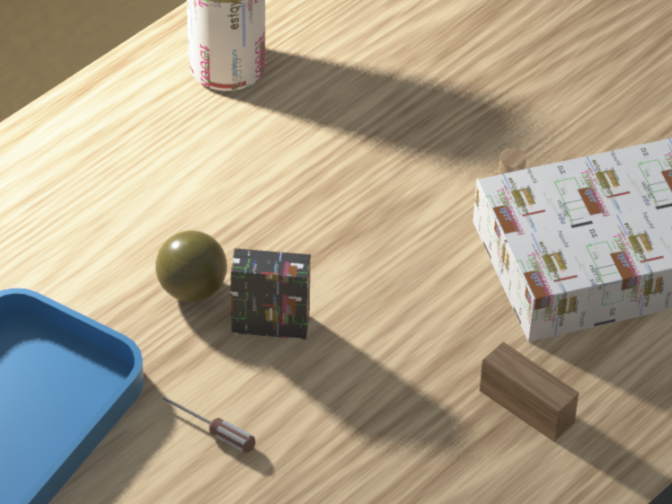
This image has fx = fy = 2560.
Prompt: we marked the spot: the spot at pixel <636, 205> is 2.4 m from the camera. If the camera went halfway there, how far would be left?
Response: 1.2 m.

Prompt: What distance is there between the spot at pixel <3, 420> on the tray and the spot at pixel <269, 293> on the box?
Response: 0.3 m.

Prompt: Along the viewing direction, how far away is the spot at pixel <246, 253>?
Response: 2.3 m.

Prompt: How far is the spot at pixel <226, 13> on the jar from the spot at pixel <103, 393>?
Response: 0.4 m.

